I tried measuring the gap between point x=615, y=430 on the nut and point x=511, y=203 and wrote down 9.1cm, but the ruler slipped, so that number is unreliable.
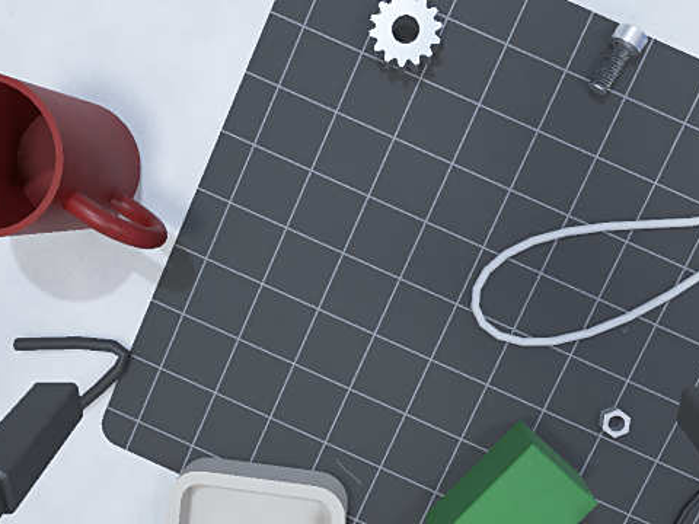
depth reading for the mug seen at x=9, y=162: 33.8cm
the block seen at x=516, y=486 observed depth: 30.8cm
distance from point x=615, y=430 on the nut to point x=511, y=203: 12.7cm
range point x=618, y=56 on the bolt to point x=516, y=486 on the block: 20.8cm
